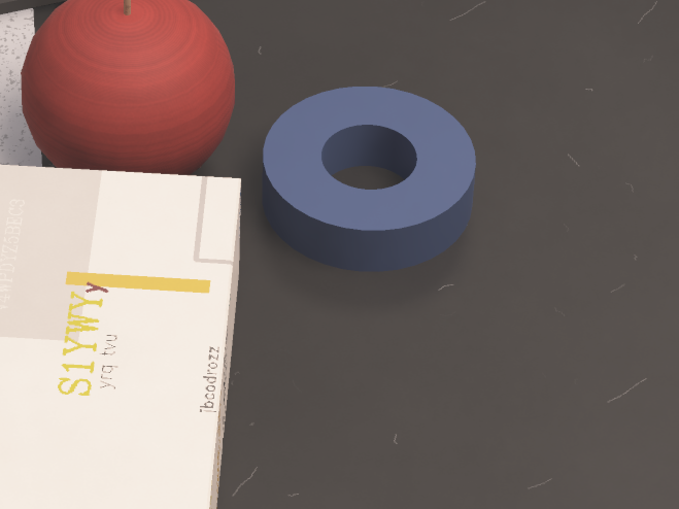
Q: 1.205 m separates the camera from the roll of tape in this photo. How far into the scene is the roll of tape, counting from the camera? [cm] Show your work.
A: Distance ≈ 120.5 cm (from the question)
So the depth is 120.5 cm.
